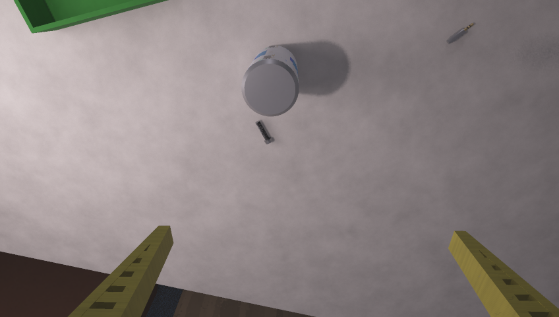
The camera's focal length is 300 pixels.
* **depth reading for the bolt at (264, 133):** 489 millimetres
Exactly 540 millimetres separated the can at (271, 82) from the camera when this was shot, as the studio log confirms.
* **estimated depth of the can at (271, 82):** 540 millimetres
